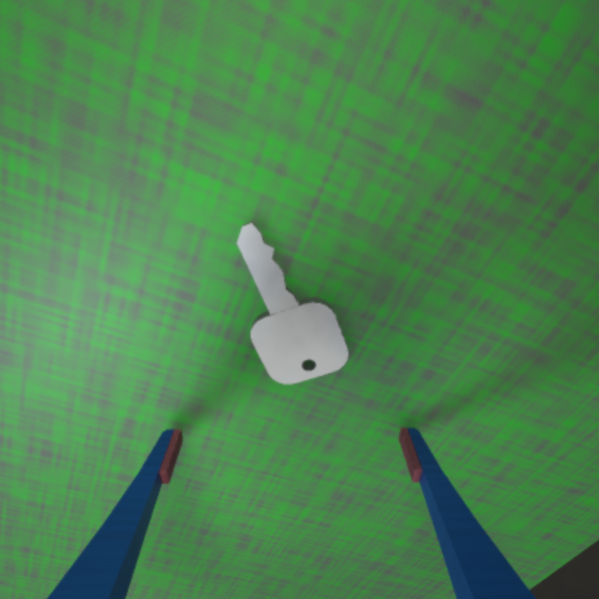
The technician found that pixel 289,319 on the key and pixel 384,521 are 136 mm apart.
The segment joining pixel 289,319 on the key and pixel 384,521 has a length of 136 mm.
